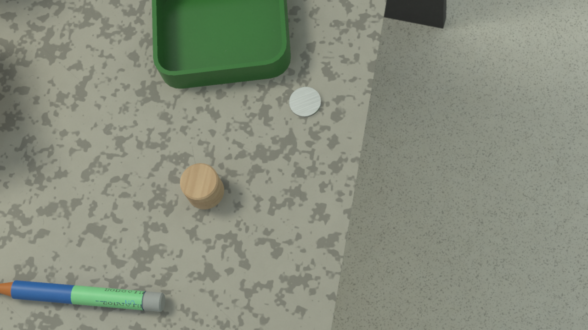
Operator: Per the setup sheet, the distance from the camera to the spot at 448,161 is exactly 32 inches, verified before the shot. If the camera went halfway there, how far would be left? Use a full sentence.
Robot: It works out to 16 inches.
